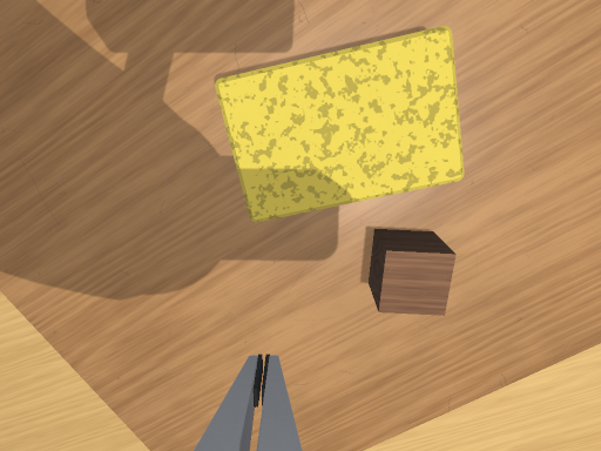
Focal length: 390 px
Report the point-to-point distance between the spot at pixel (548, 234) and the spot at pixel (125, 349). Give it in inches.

10.1 inches

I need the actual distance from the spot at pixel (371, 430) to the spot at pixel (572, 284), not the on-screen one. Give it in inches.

6 inches

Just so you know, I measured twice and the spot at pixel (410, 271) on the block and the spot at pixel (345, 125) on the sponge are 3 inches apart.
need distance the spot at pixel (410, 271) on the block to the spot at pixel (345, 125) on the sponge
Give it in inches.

3 inches

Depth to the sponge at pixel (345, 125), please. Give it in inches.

6.8 inches

